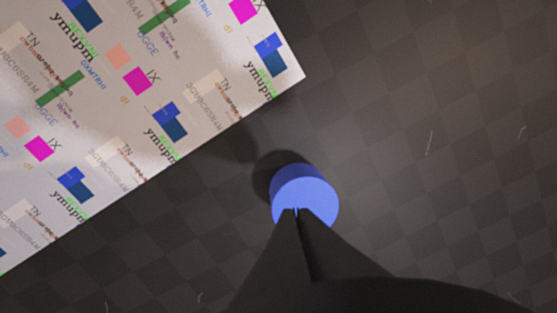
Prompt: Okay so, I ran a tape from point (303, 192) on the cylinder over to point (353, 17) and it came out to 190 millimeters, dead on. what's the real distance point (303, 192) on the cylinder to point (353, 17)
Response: Straight line: 190 millimeters.

